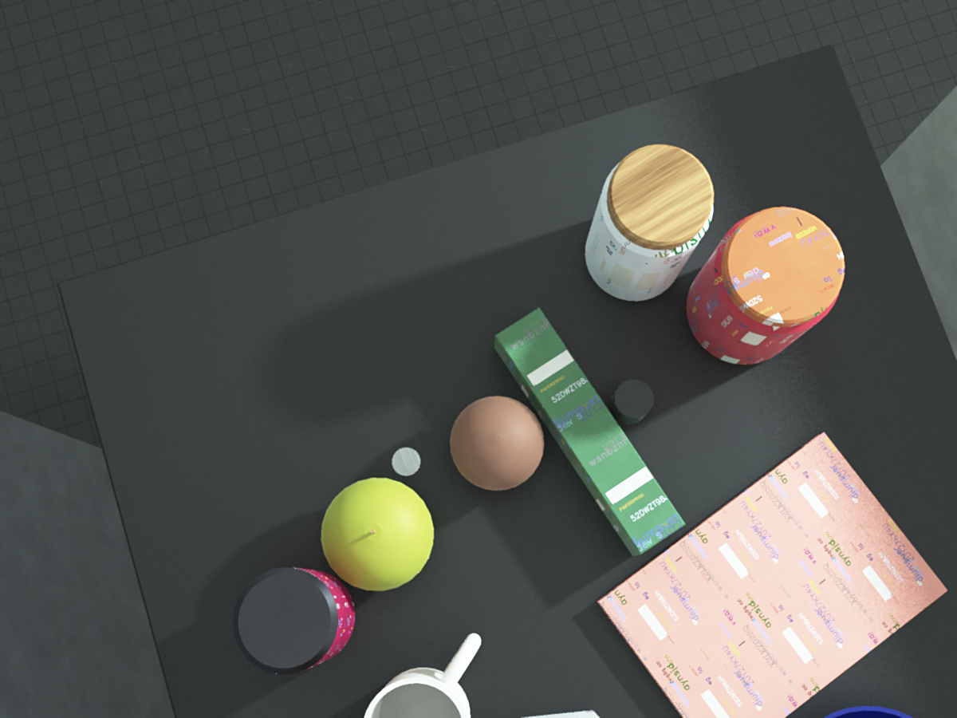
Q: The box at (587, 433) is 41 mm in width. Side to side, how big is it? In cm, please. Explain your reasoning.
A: Physical span ≈ 4.1 cm (given)
No estimate is needed, so the answer is 4.1 cm.
